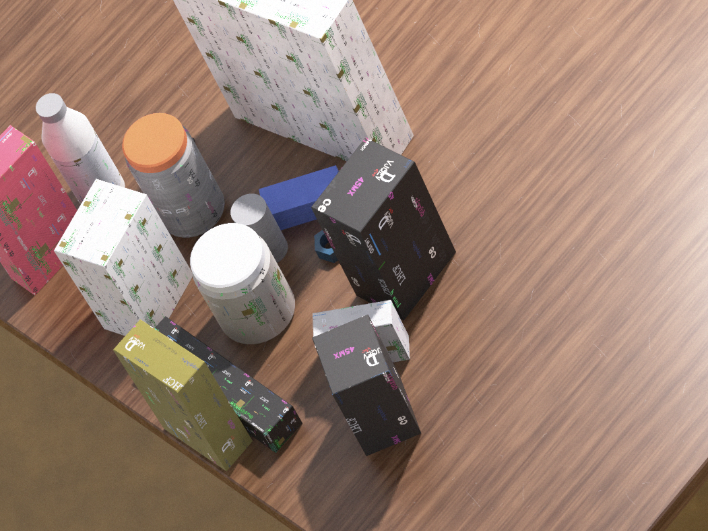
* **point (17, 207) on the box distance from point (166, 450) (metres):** 1.1
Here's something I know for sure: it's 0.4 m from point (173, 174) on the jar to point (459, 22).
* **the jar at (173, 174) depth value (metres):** 3.7
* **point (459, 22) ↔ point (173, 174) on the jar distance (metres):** 0.4
